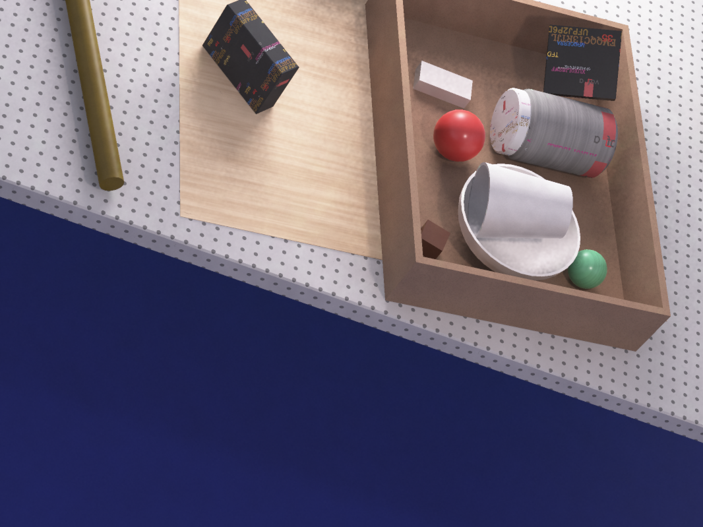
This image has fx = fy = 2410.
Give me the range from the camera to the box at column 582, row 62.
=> 2.67 m
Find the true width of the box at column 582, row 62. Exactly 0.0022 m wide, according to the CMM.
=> About 0.08 m, going by the photo. Is 0.0022 m a typo?
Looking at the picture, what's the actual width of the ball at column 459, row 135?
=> 0.06 m
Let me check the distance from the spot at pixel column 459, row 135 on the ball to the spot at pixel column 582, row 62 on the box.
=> 0.18 m
